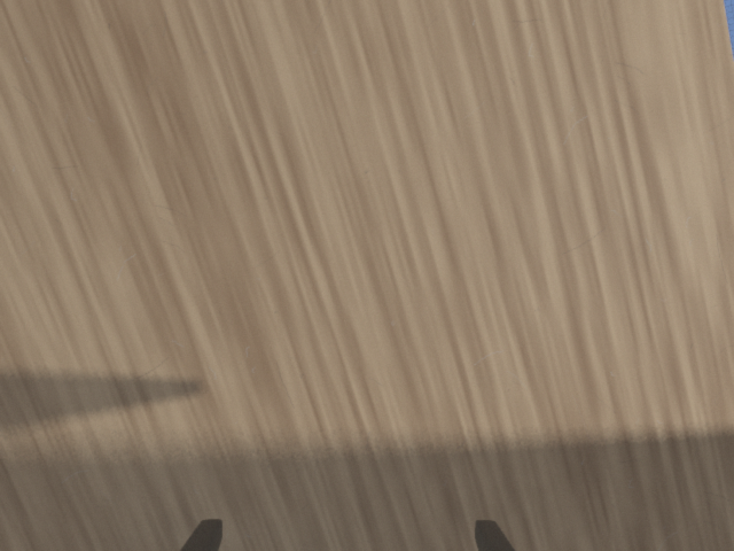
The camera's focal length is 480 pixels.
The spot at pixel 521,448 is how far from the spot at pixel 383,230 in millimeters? Roughly 134 millimetres in a straight line.
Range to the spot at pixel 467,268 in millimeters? The spot at pixel 467,268 sits about 236 millimetres away.
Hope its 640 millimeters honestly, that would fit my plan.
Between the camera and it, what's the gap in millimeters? Its depth is about 236 millimetres.
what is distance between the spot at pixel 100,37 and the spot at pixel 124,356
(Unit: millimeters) That's roughly 150 millimetres.
